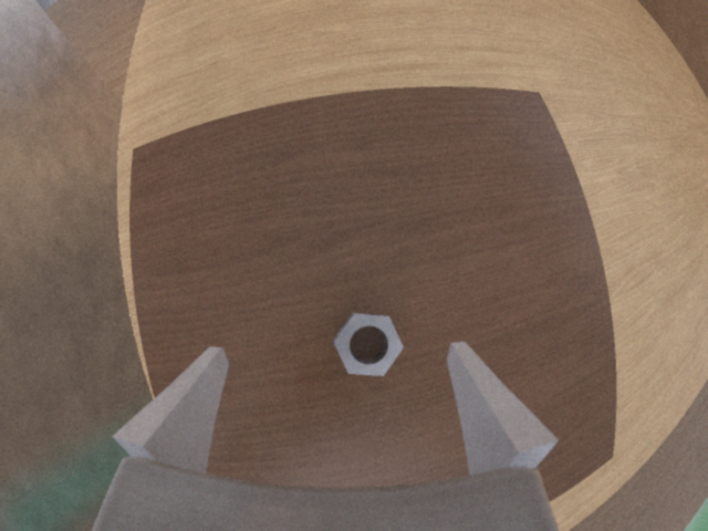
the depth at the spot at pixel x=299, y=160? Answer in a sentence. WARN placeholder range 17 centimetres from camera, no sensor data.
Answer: The camera is 22 centimetres from the spot at pixel x=299, y=160.
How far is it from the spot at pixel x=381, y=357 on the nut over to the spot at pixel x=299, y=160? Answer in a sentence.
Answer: It's about 16 centimetres.
